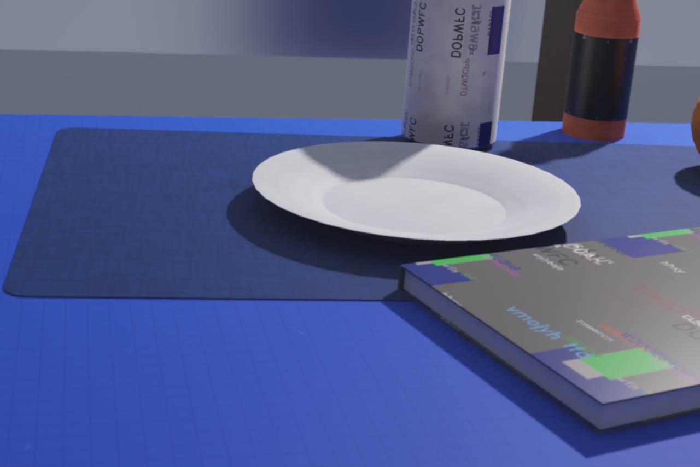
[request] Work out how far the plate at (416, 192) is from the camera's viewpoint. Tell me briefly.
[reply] The plate at (416, 192) sits 731 millimeters from the camera.
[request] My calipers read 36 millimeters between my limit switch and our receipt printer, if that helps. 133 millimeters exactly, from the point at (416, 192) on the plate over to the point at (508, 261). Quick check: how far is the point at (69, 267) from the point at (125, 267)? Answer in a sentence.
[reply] The point at (69, 267) and the point at (125, 267) are 25 millimeters apart.
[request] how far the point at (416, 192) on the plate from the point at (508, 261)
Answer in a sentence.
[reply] The segment joining the point at (416, 192) on the plate and the point at (508, 261) has a length of 133 millimeters.
